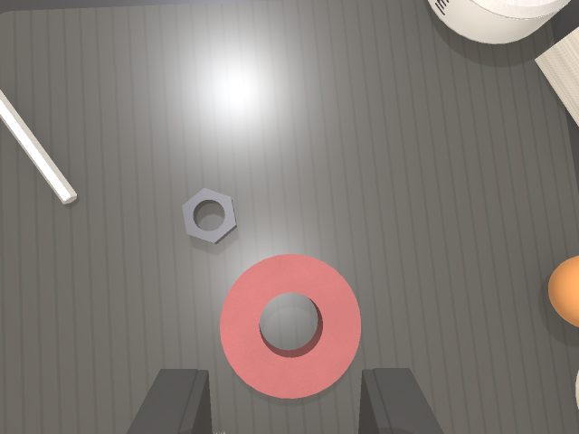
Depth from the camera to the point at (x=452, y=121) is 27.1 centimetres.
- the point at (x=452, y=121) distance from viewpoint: 27.1 centimetres
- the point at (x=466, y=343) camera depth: 25.6 centimetres
